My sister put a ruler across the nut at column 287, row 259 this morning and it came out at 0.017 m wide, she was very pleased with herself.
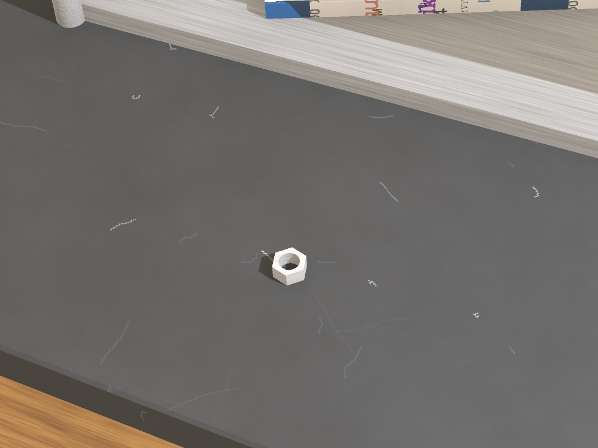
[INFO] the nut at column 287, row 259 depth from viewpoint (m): 0.825
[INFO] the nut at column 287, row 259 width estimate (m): 0.017
